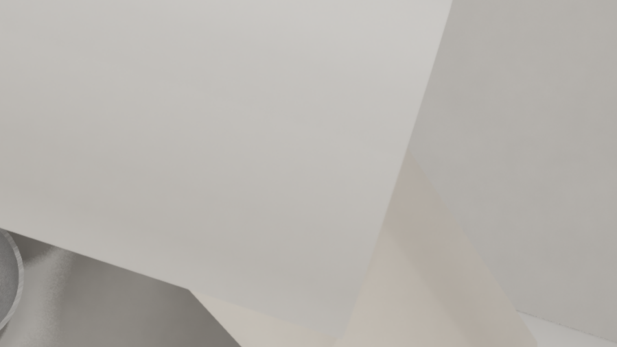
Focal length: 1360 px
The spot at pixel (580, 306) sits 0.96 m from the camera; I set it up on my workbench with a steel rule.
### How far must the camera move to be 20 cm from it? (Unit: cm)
76 cm

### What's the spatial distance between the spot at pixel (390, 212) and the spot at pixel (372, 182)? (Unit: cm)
6.8 cm

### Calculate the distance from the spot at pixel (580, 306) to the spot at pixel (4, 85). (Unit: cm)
63.9 cm

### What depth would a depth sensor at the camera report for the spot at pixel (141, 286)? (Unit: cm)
95.5 cm

